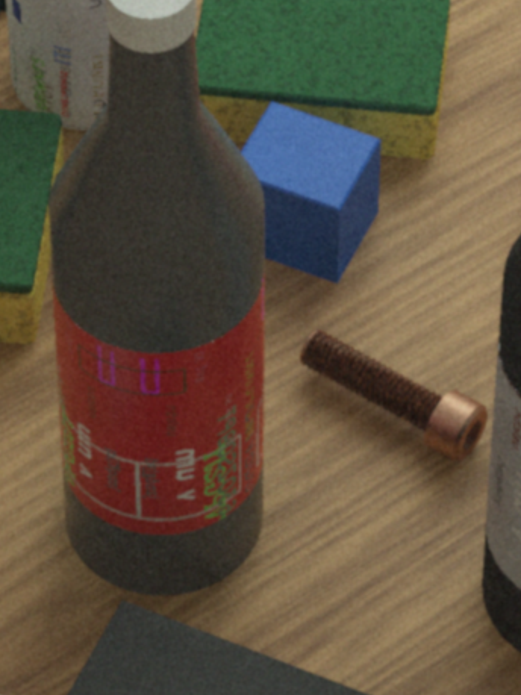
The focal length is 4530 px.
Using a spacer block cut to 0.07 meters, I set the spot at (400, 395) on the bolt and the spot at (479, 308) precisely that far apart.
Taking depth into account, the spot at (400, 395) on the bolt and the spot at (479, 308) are 0.07 meters apart.
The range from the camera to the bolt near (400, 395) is 1.79 meters.
